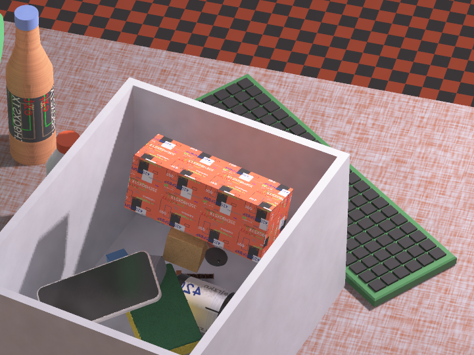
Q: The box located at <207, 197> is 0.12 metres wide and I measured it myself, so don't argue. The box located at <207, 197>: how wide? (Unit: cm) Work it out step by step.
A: Physical size ~ 12.0 cm (your figure)
There's nothing to calculate: the width is 12.0 cm.
